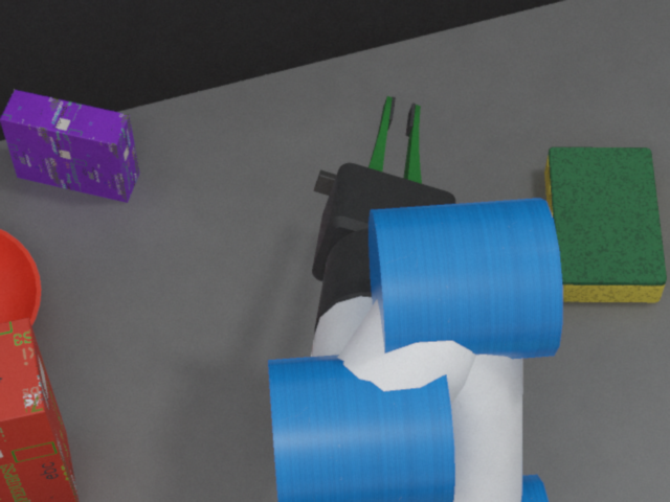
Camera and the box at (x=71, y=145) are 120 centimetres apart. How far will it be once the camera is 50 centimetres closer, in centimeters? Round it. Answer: 70 centimetres
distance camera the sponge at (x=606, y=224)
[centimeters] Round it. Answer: 120 centimetres
